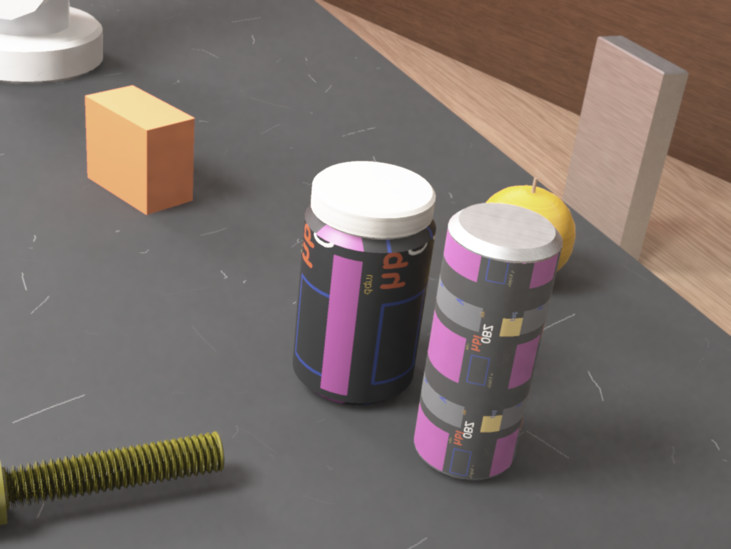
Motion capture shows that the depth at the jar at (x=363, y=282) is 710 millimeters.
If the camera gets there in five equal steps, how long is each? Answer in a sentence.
Going by the figure you gave, it's 142 millimeters.

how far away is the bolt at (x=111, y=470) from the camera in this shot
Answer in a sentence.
The range from the camera to the bolt at (x=111, y=470) is 646 millimeters.

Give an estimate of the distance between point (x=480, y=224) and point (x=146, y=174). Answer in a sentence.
A string stretched from point (x=480, y=224) to point (x=146, y=174) would measure 431 millimeters.

